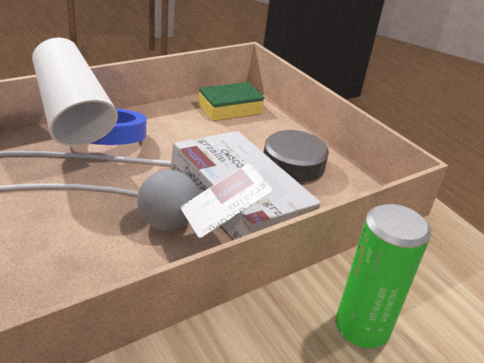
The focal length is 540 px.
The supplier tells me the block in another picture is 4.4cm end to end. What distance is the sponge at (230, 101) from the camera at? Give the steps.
Real size ≈ 9.9 cm
Edge pixels: (200, 105), (264, 97)
Apparent size = sqrt((264 - 200)^2 + (105 - 97)^2) = 64 px
Depth = focal length * real size / apparent size = 540 * 9.9 / 64 = 83.5 cm
